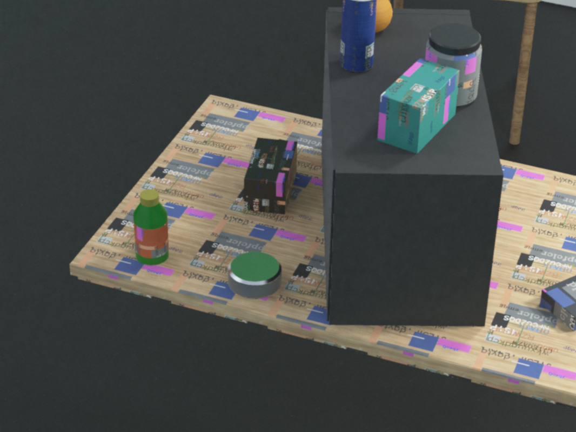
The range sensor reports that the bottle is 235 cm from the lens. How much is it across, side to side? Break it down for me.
Distance ≈ 235.0 cm (as stated)
Opposite edges: (134, 228), (167, 226)
Size in the image = sqrt((167 - 134)^2 + (228 - 226)^2) = 33 px
Focal length ≈ 1480 px
True size = distance * size in the image / focal length = 235.0 * 33 / 1480 = 5.2 cm
